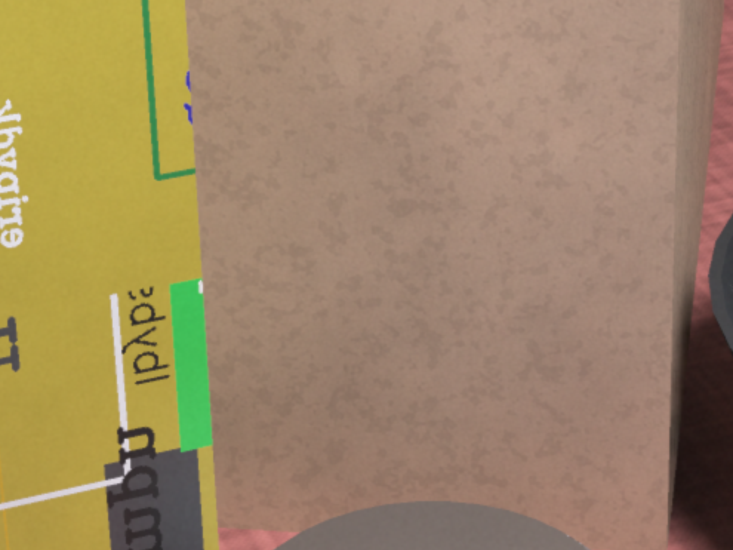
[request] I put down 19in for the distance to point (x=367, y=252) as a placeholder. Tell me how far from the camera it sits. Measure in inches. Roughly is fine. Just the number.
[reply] 25
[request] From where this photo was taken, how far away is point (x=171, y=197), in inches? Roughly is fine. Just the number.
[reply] 22
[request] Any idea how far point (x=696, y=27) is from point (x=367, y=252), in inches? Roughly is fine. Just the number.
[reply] 4
